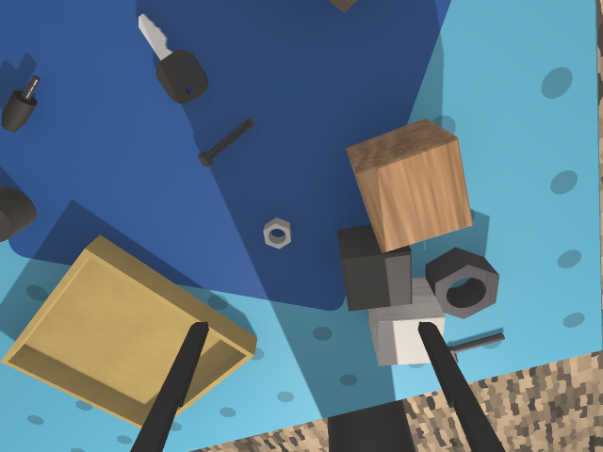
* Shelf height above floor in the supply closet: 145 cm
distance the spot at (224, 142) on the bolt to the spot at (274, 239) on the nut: 7 cm.
